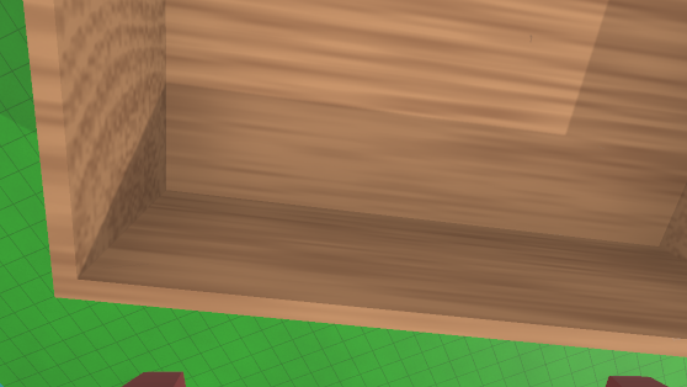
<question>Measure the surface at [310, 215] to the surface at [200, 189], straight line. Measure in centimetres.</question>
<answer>4.9</answer>
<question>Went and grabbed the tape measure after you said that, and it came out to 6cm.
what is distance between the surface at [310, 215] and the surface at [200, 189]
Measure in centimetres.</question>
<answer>6</answer>
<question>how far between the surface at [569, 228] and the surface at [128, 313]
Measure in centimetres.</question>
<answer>25.8</answer>
